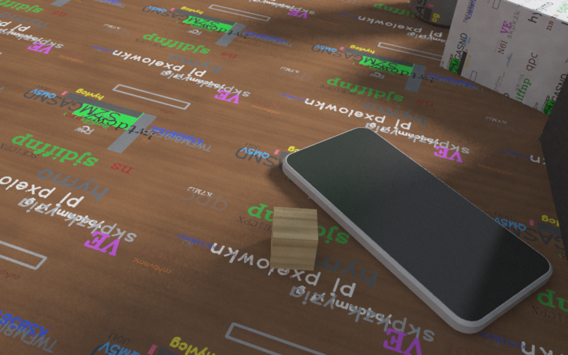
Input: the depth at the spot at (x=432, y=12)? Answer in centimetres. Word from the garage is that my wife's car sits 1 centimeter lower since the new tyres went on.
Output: It's 52 centimeters away.
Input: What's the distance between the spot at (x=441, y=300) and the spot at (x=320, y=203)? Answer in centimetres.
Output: It's about 8.7 centimeters.
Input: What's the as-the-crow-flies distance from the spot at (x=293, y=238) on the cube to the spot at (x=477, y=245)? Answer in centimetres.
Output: The distance is about 9.9 centimeters.
